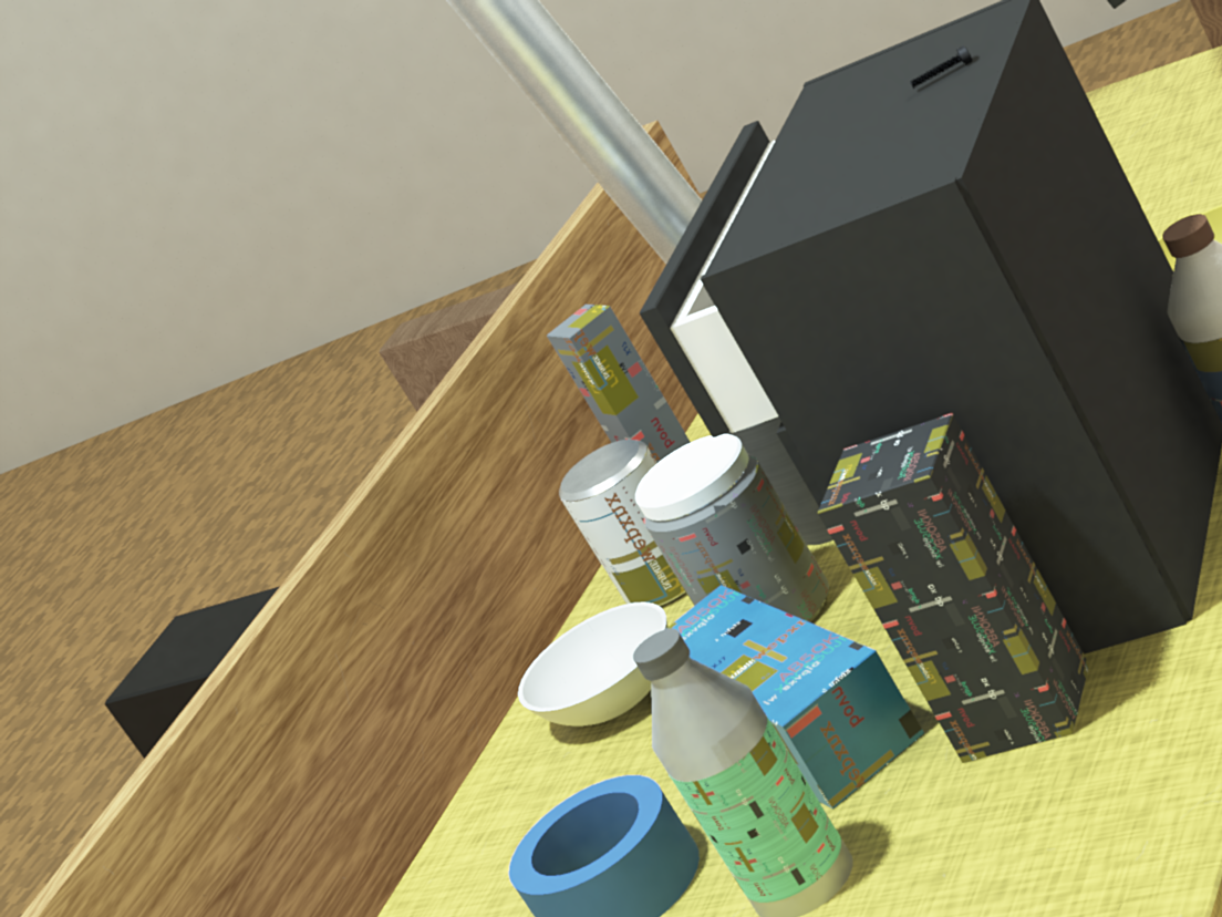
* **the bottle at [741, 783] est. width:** 0.06 metres.
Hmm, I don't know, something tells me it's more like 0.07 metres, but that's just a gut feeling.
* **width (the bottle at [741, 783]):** 0.06 metres.
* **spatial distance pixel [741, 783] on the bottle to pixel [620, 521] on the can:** 0.47 metres.
